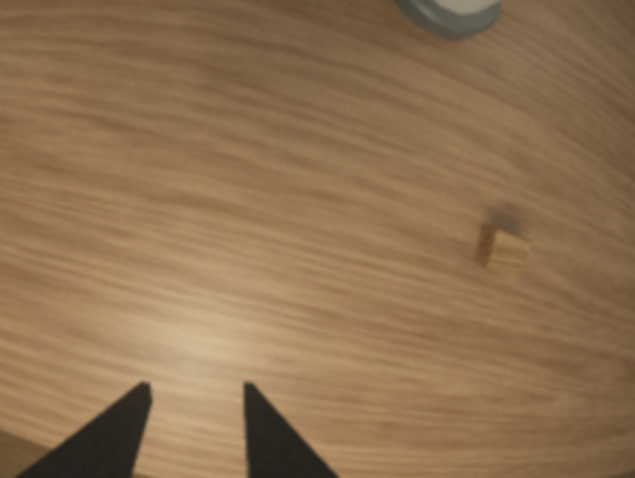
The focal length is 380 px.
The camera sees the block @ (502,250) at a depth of 251 mm.
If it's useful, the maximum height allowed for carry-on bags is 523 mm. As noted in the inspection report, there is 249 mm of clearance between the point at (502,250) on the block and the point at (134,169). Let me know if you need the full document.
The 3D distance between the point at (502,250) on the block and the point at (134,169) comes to 249 mm.
